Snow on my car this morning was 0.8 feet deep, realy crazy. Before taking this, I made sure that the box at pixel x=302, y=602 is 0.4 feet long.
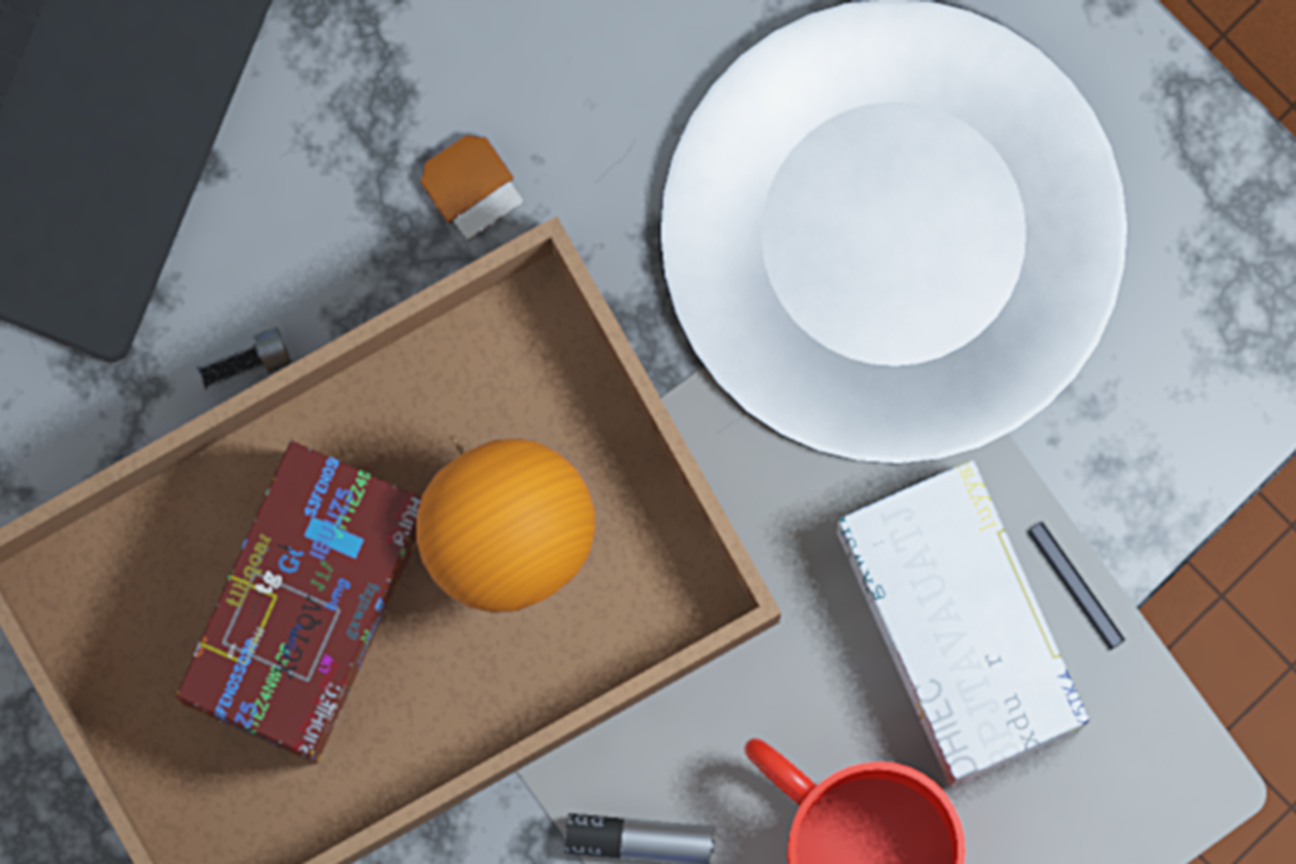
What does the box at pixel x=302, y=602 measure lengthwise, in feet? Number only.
0.4
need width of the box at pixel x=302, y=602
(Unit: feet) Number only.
0.2
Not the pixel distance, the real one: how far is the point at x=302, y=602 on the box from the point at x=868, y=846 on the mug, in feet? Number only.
0.9
